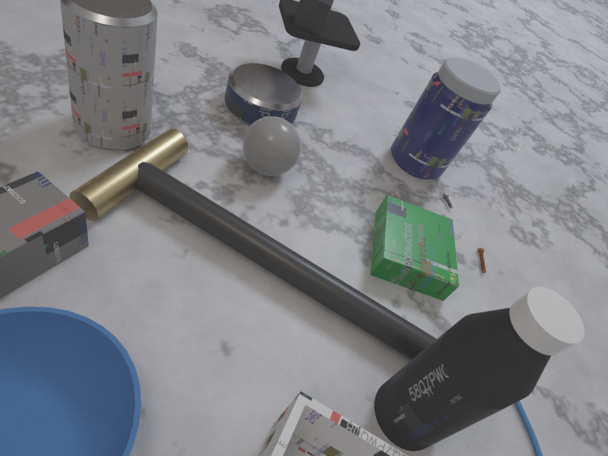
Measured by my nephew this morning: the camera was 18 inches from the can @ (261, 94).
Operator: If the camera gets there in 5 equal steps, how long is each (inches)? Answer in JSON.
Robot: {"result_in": 3.6}
